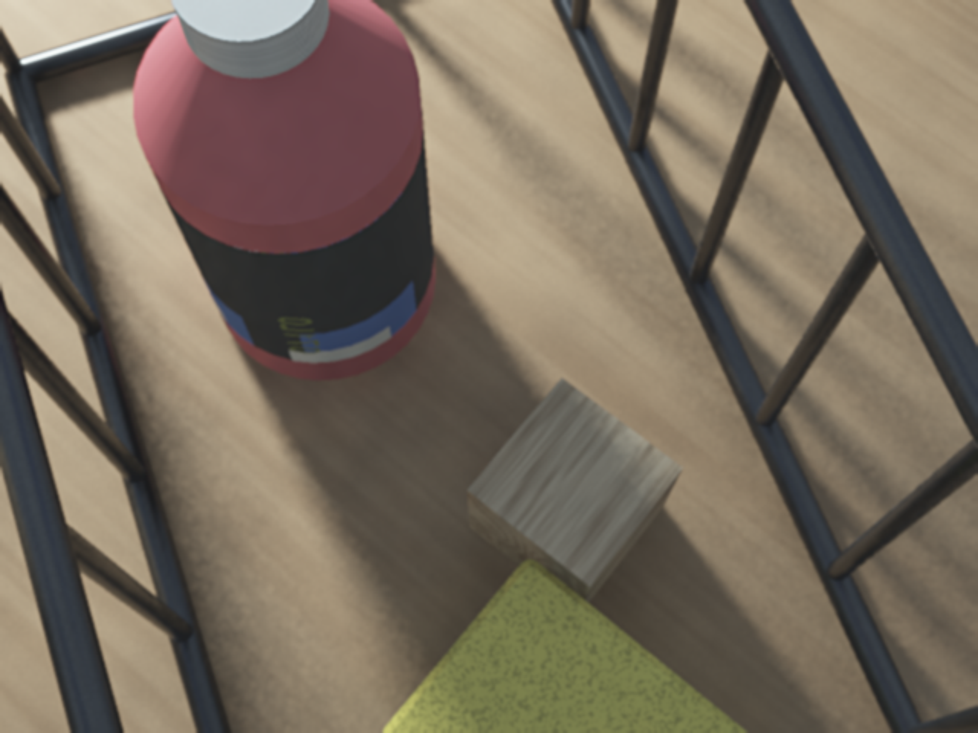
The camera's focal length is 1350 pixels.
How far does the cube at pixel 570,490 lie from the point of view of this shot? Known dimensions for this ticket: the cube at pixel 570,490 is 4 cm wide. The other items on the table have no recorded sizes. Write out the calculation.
Real size ≈ 4.0 cm (as stated)
Endpoints: (506, 443), (634, 542)
Apparent size = √((634 − 506)² + (542 − 443)²) = 162 px
Distance = focal length × real size ÷ apparent size = 1350 × 4.0 ÷ 162 = 33.3 cm
